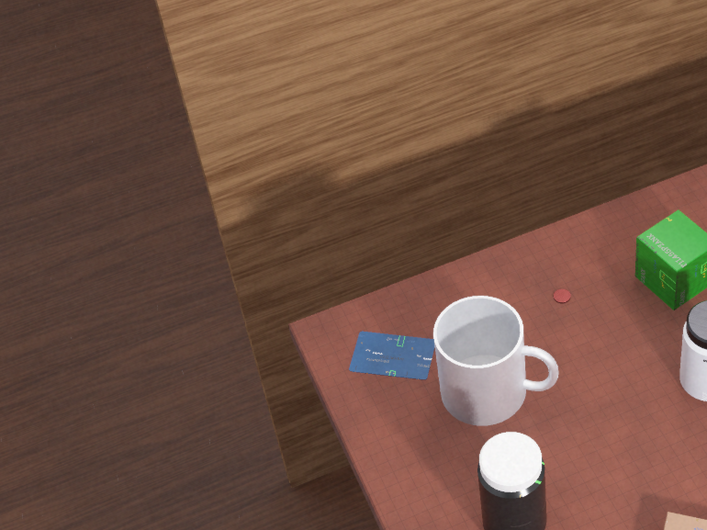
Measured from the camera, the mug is 1.57 meters away.
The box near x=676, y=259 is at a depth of 1.58 meters.
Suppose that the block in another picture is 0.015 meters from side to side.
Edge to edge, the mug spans 0.1 meters.
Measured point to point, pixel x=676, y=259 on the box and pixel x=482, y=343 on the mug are 0.23 meters apart.
